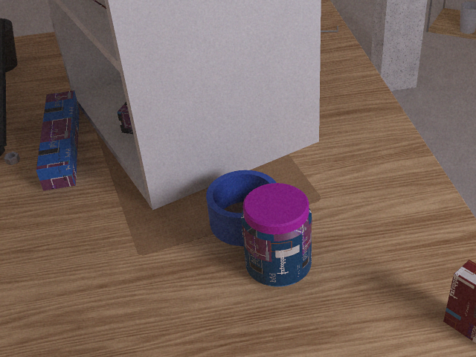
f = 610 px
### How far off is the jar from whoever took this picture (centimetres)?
65.7 cm

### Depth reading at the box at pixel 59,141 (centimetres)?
90.7 cm

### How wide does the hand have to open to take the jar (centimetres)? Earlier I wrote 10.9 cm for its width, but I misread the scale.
7.6 cm

